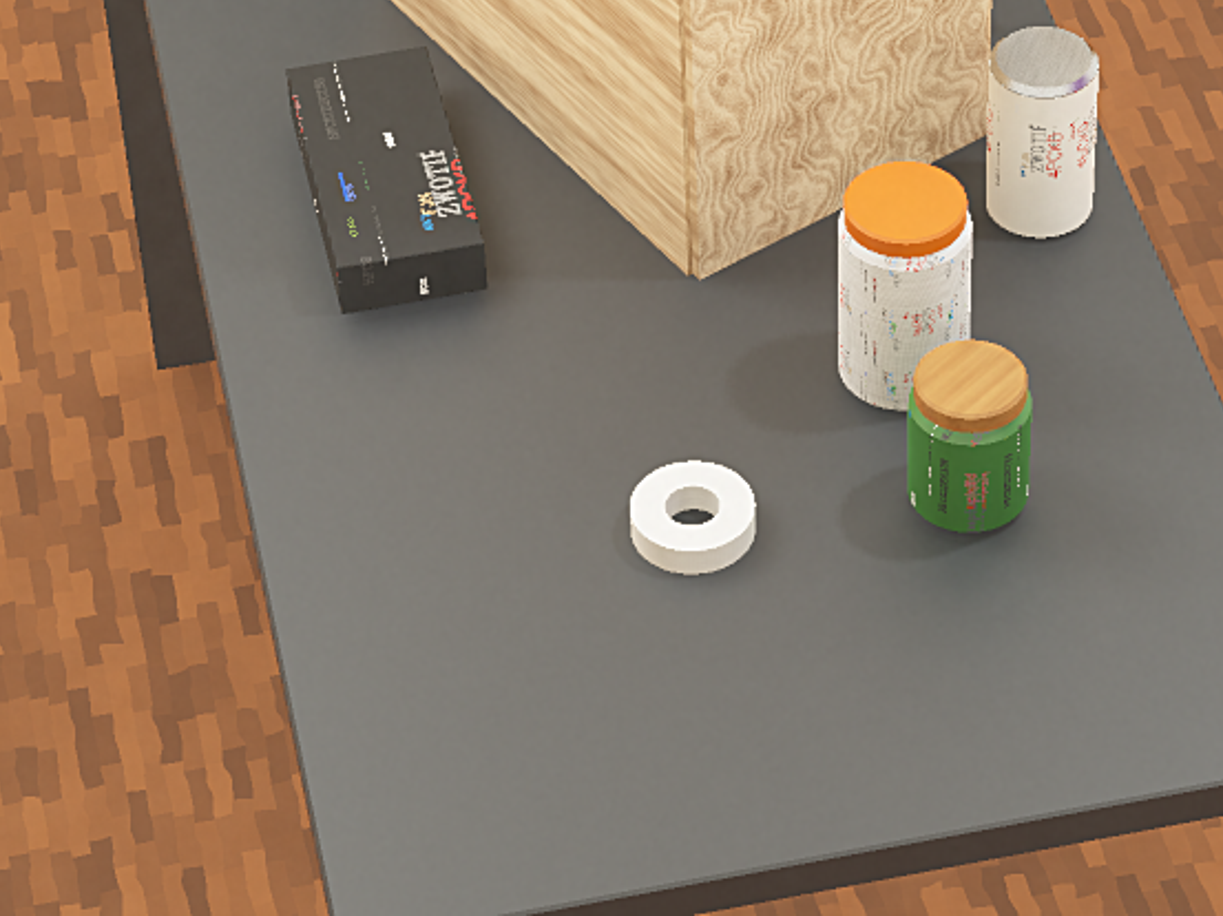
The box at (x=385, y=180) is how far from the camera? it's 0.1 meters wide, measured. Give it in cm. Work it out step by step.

Physical size = 10.0 cm (your figure)
Opposite edges: (312, 197), (458, 160)
Size in the image = √((458 - 312)² + (197 - 160)²) = 151 px
Focal length ≈ 4510 px
Distance from the camera = focal length · physical size / size in the image = 4510 · 10.0 / 151 = 298.7 cm
